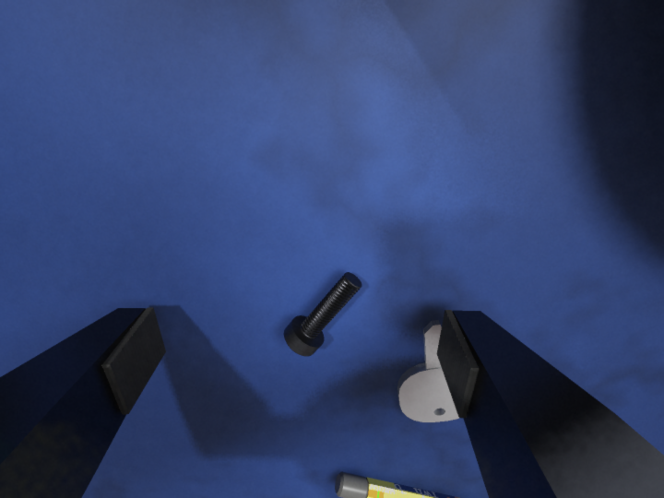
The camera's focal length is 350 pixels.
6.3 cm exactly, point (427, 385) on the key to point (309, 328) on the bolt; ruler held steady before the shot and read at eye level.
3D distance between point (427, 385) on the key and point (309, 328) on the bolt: 6.3 cm
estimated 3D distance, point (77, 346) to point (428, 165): 12.1 cm
